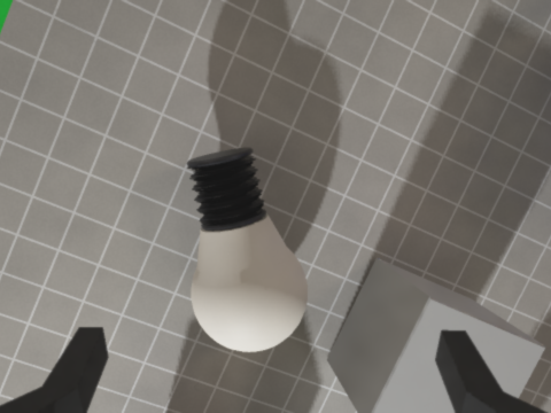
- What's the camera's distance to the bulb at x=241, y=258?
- ~7.1in
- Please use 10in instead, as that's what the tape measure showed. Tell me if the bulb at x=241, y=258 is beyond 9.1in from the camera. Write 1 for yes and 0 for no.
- 1
